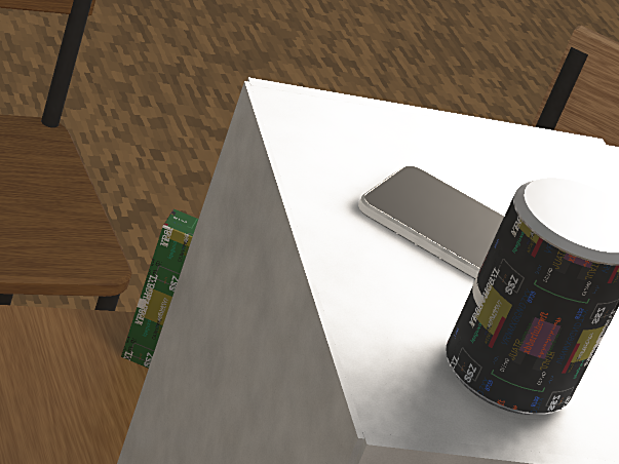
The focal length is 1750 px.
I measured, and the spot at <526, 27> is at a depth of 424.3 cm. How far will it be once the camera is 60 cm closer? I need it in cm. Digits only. 364.3
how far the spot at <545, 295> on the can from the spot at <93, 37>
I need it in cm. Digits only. 281.2
